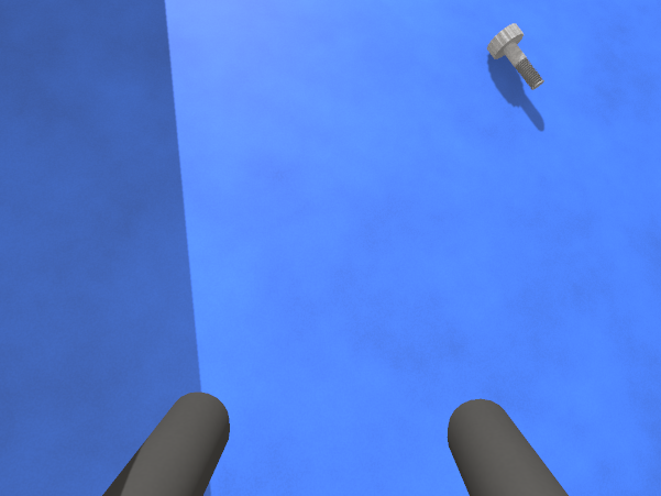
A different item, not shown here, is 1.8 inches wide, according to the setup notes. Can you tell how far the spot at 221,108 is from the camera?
About 7.9 inches.

